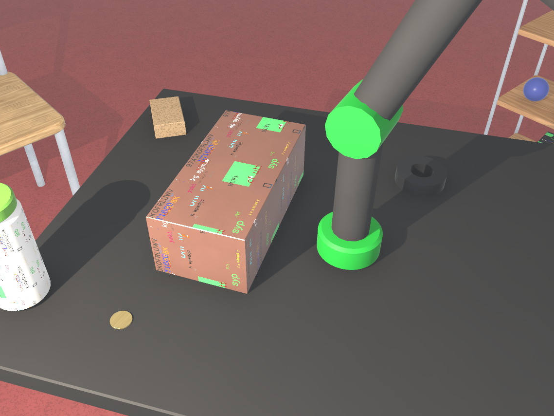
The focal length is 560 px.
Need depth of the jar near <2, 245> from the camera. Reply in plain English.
55.2 cm, roughly.
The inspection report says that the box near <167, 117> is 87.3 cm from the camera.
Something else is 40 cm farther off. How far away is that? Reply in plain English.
Going by the figure you gave, it's 127.3 cm.
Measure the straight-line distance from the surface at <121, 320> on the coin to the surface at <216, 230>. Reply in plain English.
I get 14.4 cm.
